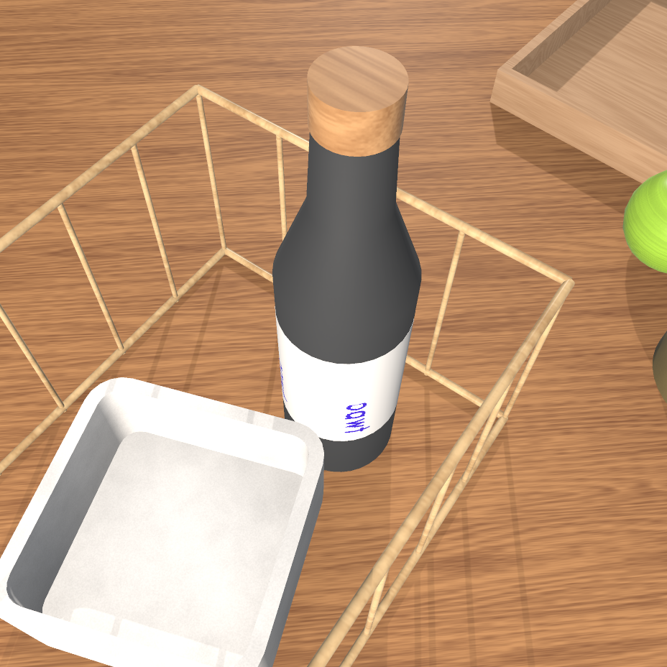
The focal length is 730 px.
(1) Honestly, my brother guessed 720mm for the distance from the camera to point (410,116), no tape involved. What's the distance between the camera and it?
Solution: Measured from the camera, point (410,116) is 547mm away.
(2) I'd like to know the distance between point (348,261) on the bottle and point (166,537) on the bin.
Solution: Between point (348,261) on the bottle and point (166,537) on the bin, the distance is 192mm.
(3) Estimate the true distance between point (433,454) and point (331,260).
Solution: Taking depth into account, point (433,454) and point (331,260) are 177mm apart.
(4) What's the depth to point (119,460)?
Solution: The distance between the lens and point (119,460) is 391mm.
